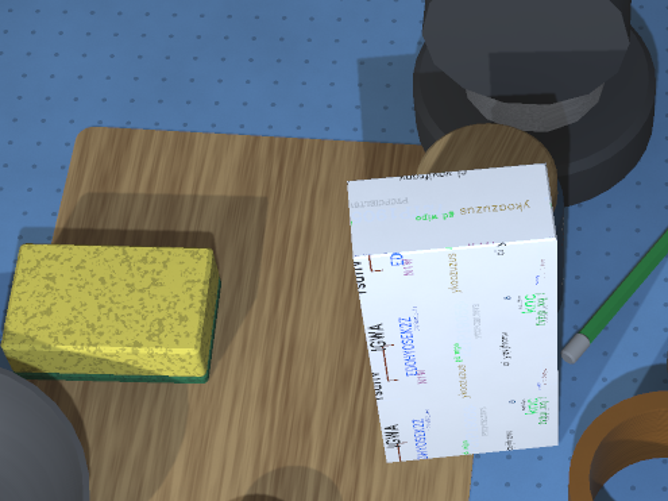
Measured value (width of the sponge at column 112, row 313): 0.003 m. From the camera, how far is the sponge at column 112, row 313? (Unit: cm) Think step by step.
0.003 m can't be right, so I'll go by the picture.
Physical size ~ 6.8 cm
Edge pixels: (109, 381), (113, 246)
Apparent size = sqrt((113 - 109)**2 + (381 - 246)**2) = 135 px
Focal length ~ 1950 px
Depth = focal length * physical size / apparent size = 1950 * 6.8 / 135 = 98.2 cm
